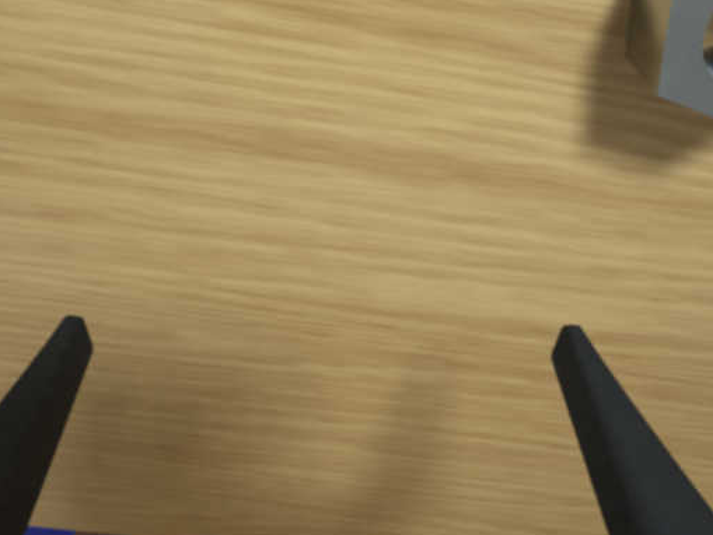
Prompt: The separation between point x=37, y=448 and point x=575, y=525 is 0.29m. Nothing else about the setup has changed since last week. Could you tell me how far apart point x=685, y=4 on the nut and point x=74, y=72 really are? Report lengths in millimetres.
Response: I get 150 millimetres.

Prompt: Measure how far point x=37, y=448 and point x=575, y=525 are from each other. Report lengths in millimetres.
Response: 290 millimetres, going by the figure you gave.

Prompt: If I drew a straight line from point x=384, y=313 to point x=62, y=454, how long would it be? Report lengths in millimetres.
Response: It comes to 174 millimetres.

